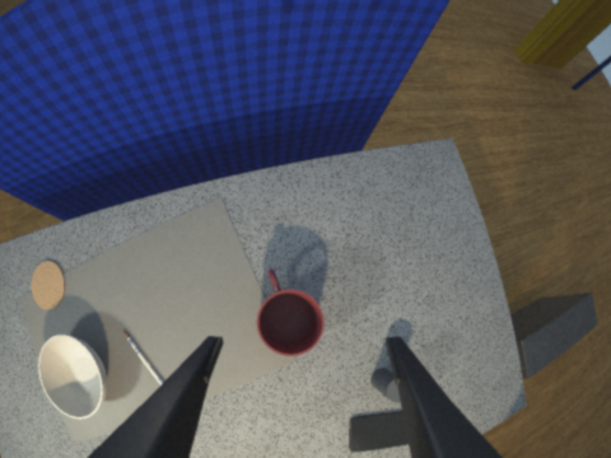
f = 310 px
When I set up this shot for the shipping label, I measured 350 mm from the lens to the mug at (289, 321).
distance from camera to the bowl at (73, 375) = 301 mm
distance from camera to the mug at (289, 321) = 350 mm
